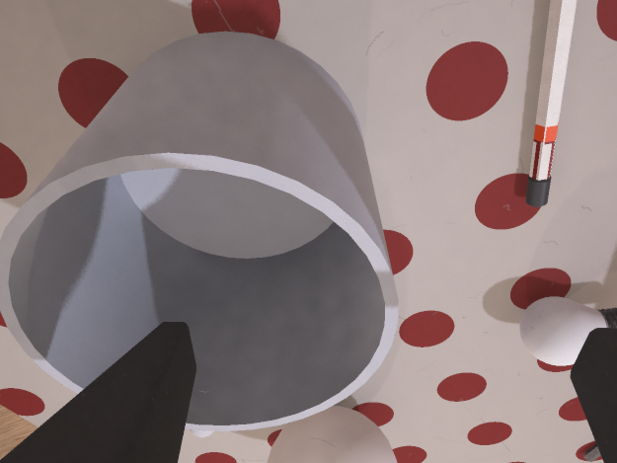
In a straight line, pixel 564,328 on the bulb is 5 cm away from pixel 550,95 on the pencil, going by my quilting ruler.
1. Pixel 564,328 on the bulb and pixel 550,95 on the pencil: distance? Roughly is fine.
The 3D distance between pixel 564,328 on the bulb and pixel 550,95 on the pencil comes to 5 cm.
